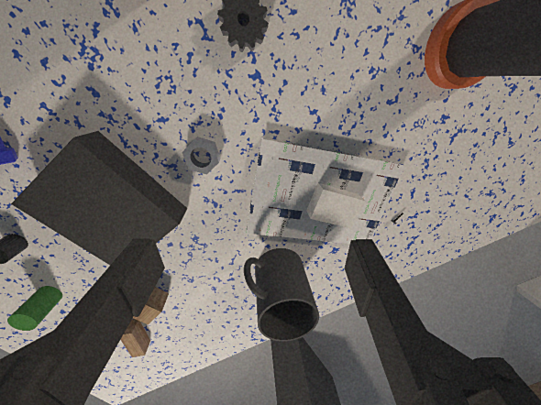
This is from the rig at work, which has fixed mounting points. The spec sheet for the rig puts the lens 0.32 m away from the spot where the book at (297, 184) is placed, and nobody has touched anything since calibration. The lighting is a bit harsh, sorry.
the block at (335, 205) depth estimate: 0.311 m
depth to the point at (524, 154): 0.349 m
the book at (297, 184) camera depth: 0.32 m
